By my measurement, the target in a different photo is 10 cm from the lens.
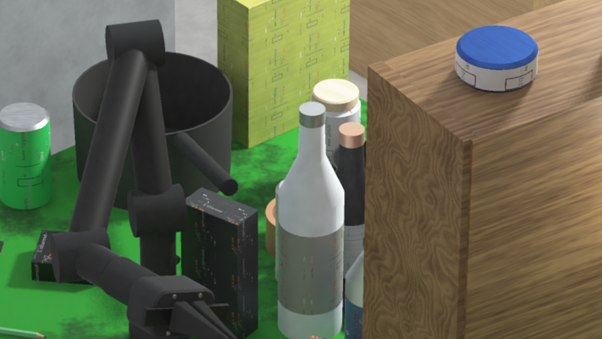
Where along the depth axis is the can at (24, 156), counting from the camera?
Around 444 cm.

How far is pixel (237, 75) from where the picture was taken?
Roughly 457 cm.

